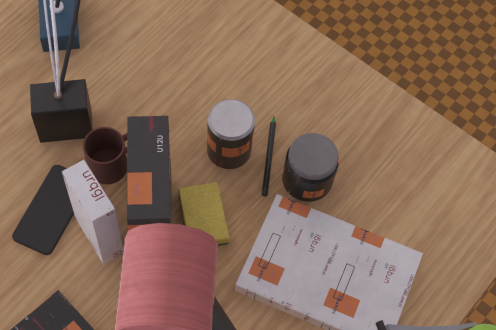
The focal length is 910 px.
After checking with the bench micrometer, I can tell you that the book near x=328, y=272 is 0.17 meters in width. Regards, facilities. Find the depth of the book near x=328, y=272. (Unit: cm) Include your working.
True size ≈ 17.0 cm, as given
Opposite edges: (308, 321), (350, 224)
Size in the image = √((350 − 308)² + (321 − 224)²) = 106 px
Distance = focal length × true size / size in the image = 910 × 17.0 / 106 = 145.9 cm
